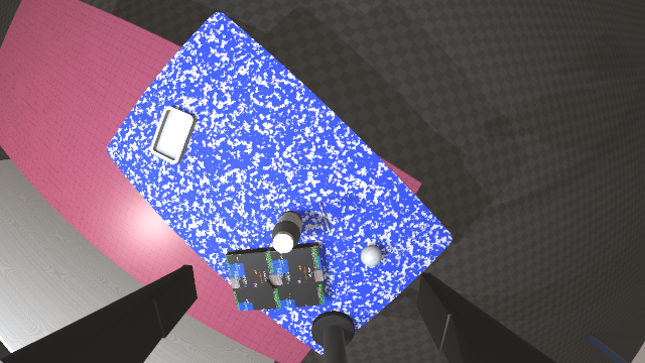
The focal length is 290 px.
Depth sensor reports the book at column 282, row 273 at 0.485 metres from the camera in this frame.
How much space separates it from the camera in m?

0.485

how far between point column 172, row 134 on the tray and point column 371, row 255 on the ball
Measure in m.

0.413

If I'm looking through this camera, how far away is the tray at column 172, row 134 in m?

0.476

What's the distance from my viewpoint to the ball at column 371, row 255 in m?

0.473

